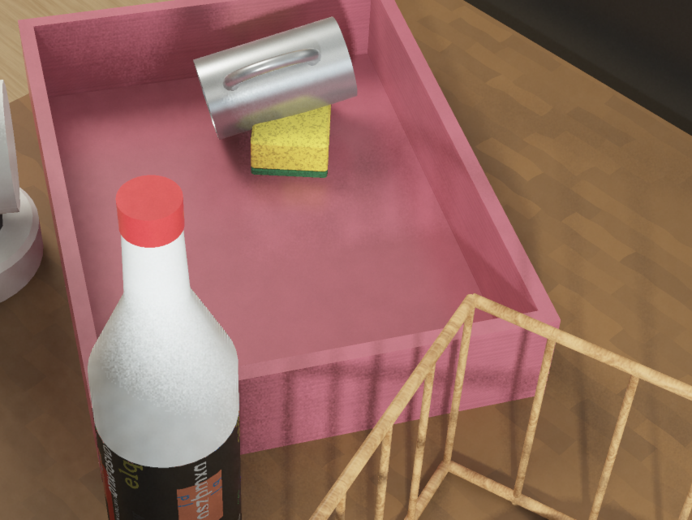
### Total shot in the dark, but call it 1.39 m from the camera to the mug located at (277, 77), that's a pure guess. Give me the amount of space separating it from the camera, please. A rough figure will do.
Roughly 1.04 m from the viewpoint.

